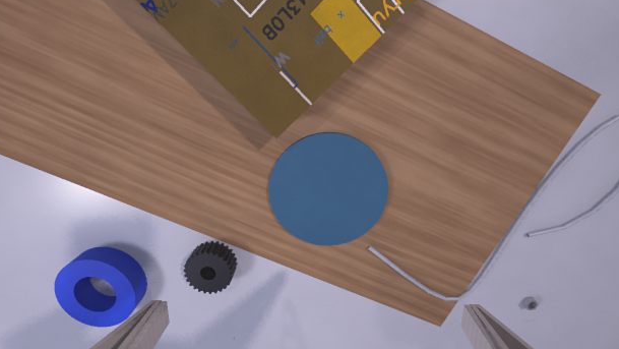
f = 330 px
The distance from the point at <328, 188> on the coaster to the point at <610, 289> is 25.4 centimeters.
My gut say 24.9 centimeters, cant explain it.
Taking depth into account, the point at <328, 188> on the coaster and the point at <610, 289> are 25.4 centimeters apart.
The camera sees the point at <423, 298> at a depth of 27.7 centimeters.
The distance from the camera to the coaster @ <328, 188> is 24.4 centimeters.
